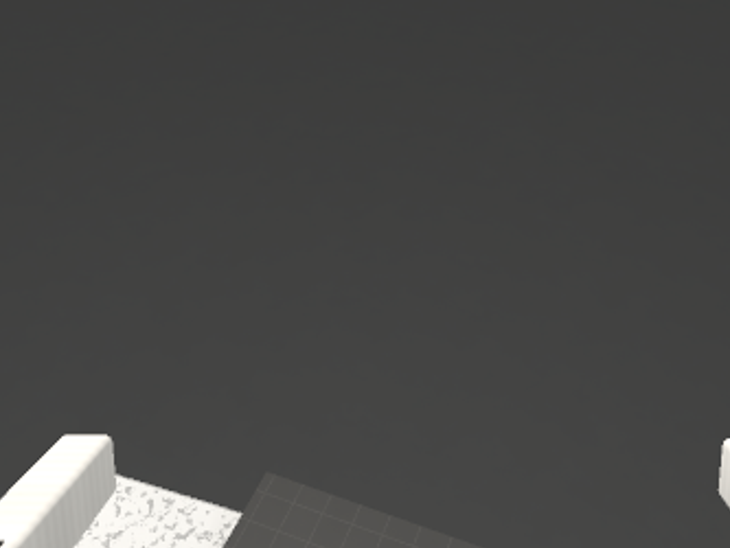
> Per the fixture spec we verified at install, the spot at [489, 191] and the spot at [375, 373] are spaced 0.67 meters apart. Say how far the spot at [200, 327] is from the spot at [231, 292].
0.12 meters
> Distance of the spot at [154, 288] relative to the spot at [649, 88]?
1.62 meters
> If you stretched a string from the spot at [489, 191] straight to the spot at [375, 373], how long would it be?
0.67 meters
